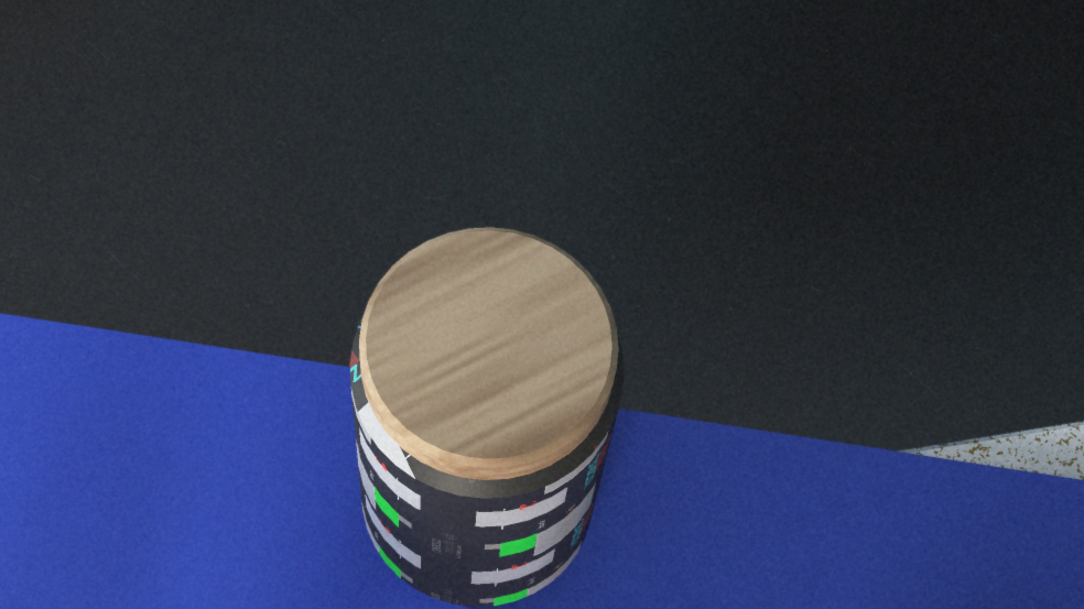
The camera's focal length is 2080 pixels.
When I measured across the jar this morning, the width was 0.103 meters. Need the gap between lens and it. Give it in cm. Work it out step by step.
Physical size ~ 10.3 cm (your figure)
Edge pixels: (354, 428), (618, 404)
Size in the image = sqrt((618 - 354)**2 + (428 - 404)**2) = 265 px
Depth = focal length * physical size / size in the image = 2080 * 10.3 / 265 = 80.8 cm
